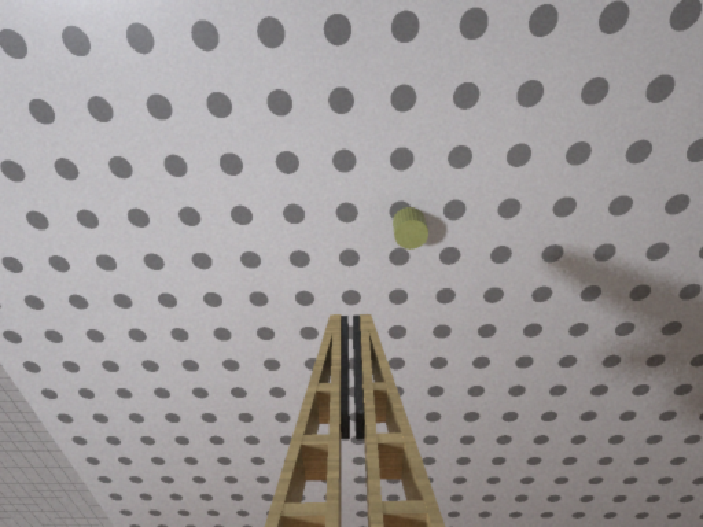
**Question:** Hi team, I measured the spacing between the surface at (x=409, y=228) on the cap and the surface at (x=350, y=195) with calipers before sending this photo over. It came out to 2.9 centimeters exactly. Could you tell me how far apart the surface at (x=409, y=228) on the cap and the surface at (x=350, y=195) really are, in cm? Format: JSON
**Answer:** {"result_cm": 2.9}

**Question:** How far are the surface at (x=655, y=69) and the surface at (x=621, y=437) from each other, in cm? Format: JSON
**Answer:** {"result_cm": 22}

